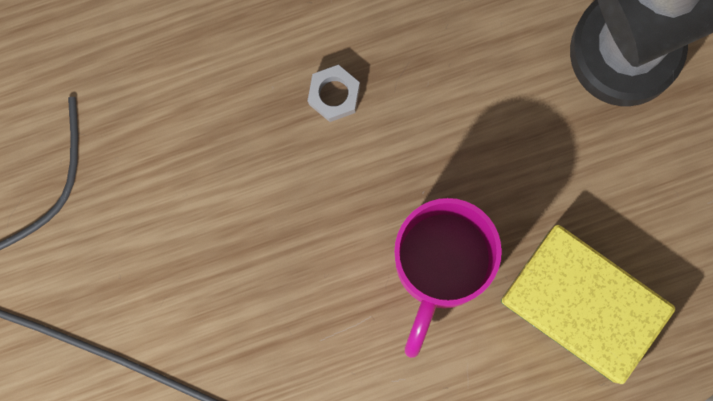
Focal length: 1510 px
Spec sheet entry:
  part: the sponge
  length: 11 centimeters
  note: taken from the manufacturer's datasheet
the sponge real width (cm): 7.2
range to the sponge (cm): 112.2
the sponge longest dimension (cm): 11
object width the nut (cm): 3.7
